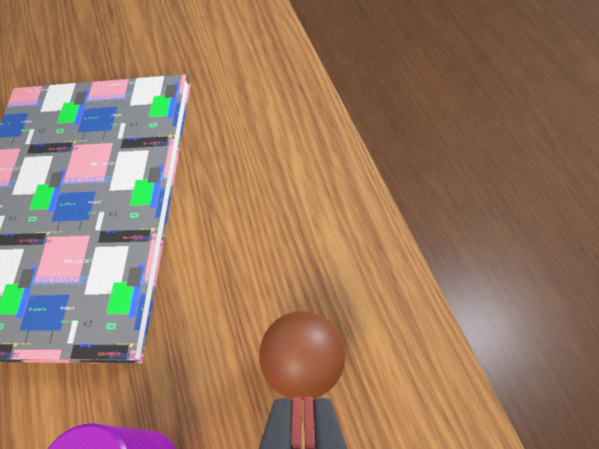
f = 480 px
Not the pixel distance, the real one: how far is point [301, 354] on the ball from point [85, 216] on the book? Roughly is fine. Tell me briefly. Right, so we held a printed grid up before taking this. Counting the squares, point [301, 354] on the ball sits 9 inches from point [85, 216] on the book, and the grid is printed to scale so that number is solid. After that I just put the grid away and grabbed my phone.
9 inches, as you mentioned.

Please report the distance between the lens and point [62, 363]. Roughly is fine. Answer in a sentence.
It's 14 inches away.

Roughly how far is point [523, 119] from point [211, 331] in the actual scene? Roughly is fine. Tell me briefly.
48 inches

